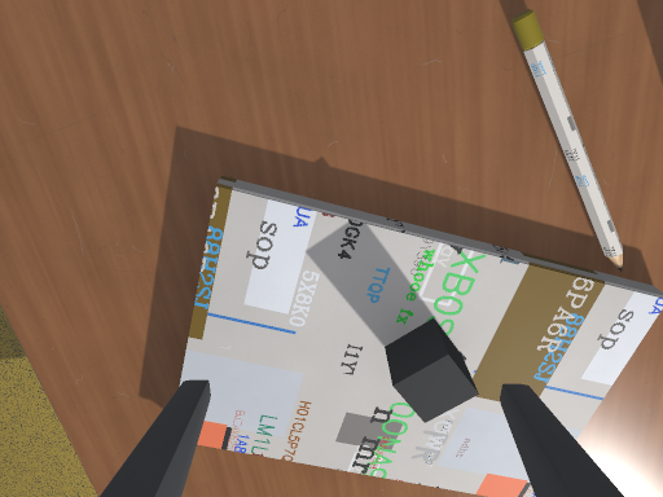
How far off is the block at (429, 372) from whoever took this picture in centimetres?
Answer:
19.4 cm
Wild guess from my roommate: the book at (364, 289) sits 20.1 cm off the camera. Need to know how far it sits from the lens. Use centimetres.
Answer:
20.8 cm
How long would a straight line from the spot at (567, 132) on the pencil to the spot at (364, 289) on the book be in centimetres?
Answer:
10.2 cm
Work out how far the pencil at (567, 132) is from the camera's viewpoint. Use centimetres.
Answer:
18.5 cm
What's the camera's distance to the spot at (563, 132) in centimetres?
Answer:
18.5 cm
